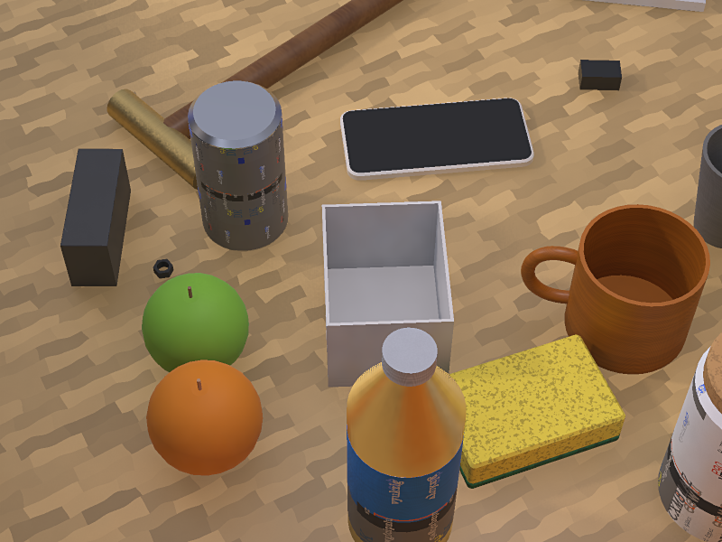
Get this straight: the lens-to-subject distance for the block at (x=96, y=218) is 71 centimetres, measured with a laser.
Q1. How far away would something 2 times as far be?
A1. 142 centimetres

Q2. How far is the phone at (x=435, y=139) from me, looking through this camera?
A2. ~78.6 centimetres

